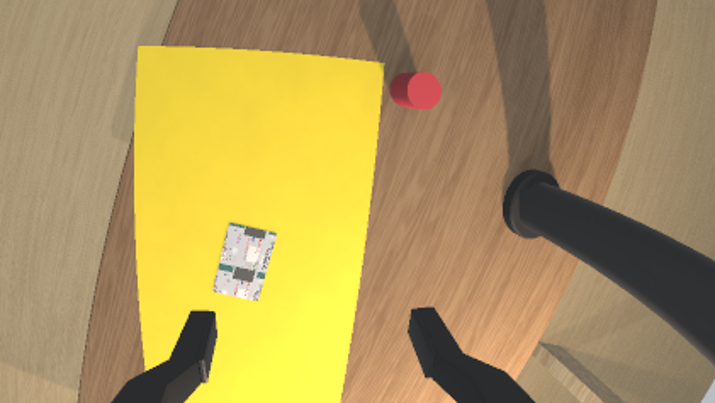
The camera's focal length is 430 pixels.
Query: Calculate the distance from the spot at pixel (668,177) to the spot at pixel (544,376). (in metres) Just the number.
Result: 1.18
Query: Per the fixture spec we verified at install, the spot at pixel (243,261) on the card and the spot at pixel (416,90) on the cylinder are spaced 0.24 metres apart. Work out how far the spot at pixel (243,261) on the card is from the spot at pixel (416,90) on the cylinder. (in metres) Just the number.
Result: 0.24
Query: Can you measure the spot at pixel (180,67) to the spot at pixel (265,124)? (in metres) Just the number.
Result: 0.099
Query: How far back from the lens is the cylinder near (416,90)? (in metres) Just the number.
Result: 0.385
